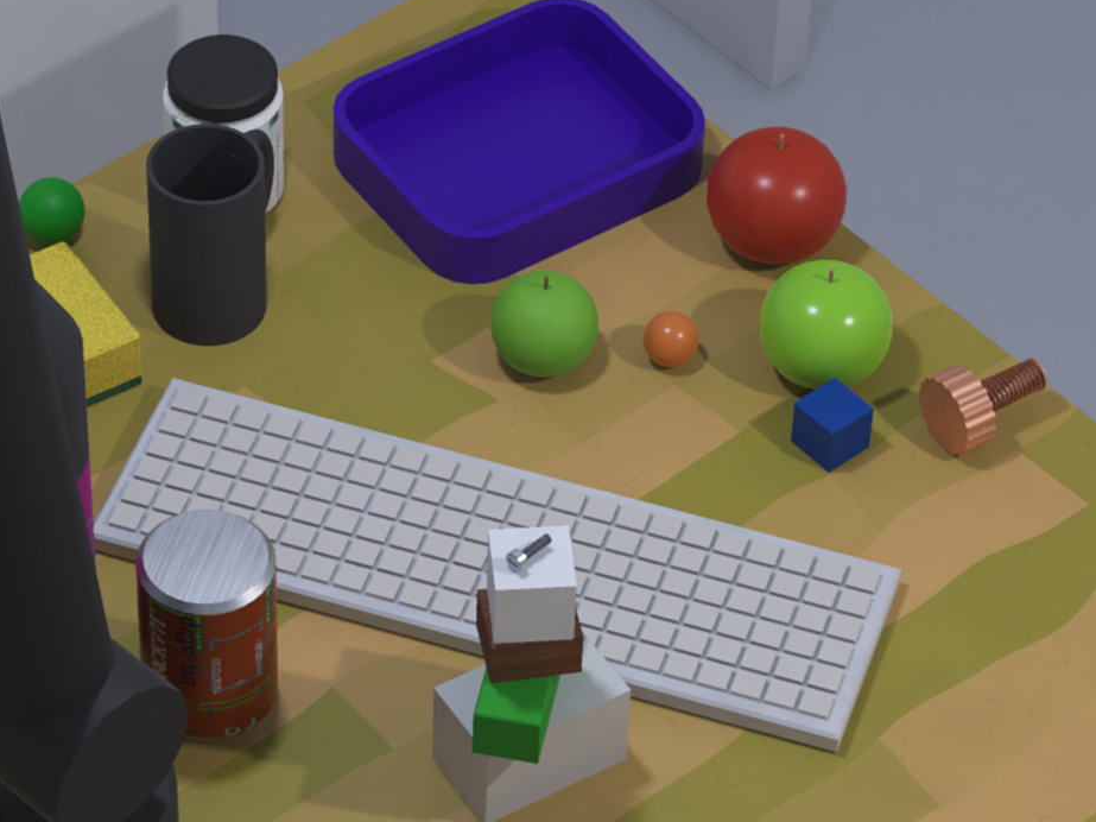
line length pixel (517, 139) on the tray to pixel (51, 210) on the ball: 0.29 m.
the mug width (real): 0.07 m.
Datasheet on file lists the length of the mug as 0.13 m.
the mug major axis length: 0.13 m.
